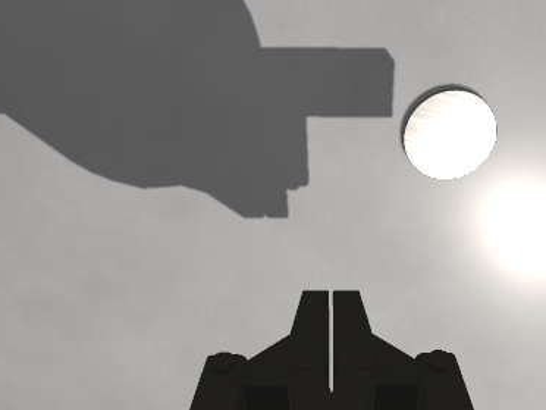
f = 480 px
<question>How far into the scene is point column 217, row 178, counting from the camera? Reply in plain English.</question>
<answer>Roughly 14.5 cm from the viewpoint.</answer>
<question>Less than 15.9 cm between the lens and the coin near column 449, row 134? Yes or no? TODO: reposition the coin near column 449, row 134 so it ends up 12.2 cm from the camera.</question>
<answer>Yes.</answer>
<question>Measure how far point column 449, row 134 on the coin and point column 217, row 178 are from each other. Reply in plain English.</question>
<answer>About 6.8 cm.</answer>
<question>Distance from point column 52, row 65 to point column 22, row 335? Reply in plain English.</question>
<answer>Somewhere around 10.1 cm.</answer>
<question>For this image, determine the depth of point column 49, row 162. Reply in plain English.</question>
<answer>The camera is 14.9 cm from point column 49, row 162.</answer>
